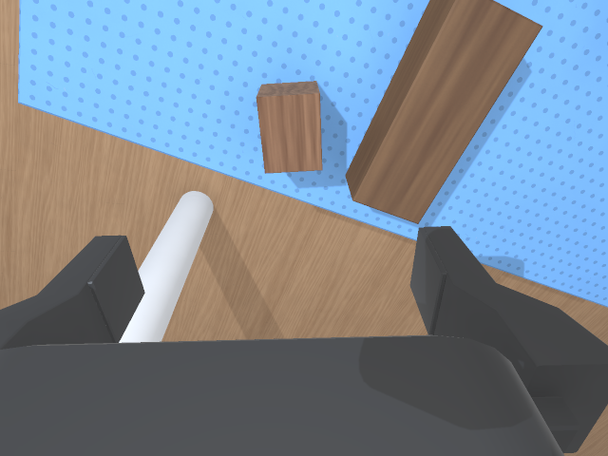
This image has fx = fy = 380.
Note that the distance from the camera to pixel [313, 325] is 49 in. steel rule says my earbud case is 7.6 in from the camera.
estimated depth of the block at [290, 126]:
9 in
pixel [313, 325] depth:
49 in
